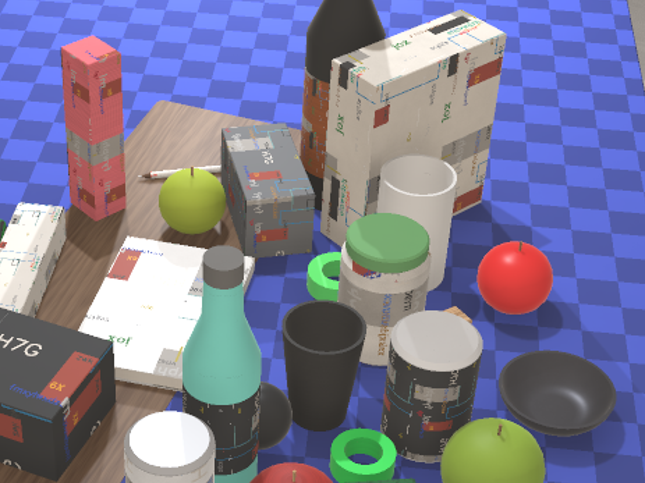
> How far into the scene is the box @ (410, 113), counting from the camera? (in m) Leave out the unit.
1.34
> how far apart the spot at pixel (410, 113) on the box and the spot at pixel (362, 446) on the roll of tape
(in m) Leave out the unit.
0.33
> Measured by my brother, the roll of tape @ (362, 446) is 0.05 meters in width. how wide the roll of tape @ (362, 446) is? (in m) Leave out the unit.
0.05
